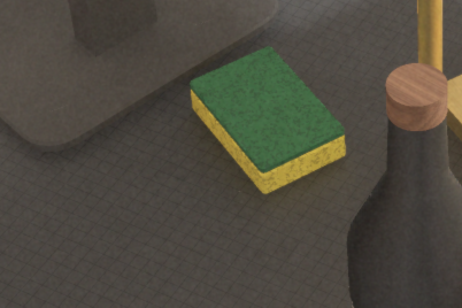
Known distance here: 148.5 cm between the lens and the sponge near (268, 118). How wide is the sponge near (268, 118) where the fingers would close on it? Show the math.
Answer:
Depth = 148.5 cm (given)
Opposite edges: (227, 151), (305, 86)
Size in pixels = sqrt((305 - 227)^2 + (151 - 86)^2) = 102 px
Focal length: about 1860 px
Physical size = depth * size in pixels / focal length = 148.5 * 102 / 1860 = 8.1 cm
